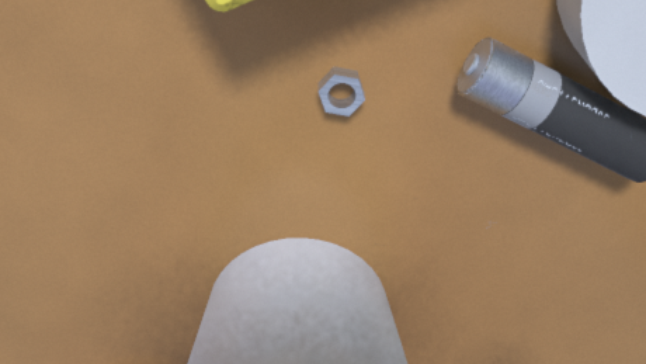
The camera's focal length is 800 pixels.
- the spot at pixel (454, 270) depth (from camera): 21.7cm
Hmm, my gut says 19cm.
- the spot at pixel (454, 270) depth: 21.7cm
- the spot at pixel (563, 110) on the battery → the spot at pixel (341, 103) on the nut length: 5cm
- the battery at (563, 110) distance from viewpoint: 17.7cm
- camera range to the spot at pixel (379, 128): 19.4cm
